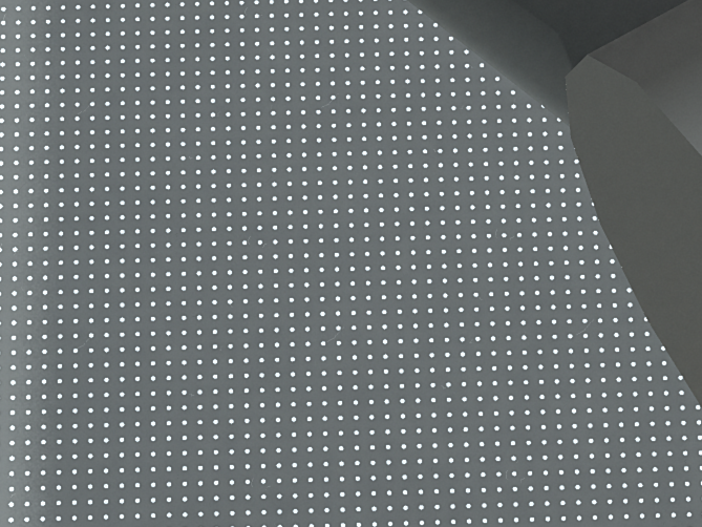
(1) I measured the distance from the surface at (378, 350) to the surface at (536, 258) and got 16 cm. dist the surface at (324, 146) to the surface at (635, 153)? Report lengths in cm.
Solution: 180.6
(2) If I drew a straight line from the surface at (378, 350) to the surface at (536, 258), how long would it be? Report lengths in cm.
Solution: 16
